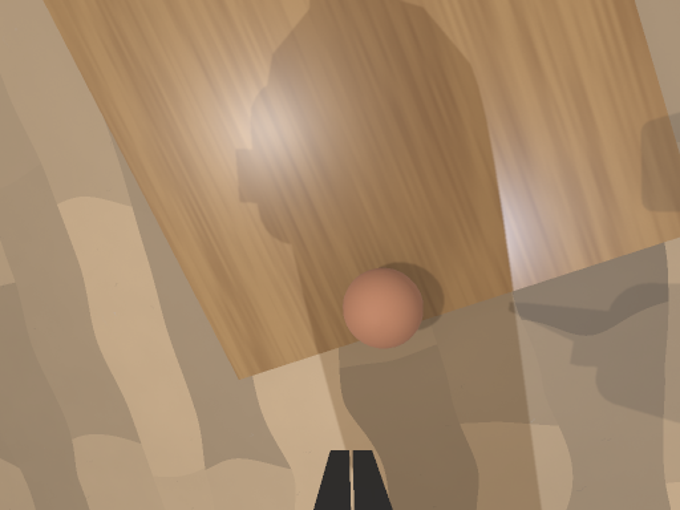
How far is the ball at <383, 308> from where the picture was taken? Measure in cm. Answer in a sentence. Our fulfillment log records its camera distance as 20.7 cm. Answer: It's 20.7 cm away.
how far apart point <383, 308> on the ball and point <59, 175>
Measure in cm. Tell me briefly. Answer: Straight line: 23.7 cm.
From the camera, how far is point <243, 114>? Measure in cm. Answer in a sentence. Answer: The camera is 24 cm from point <243, 114>.
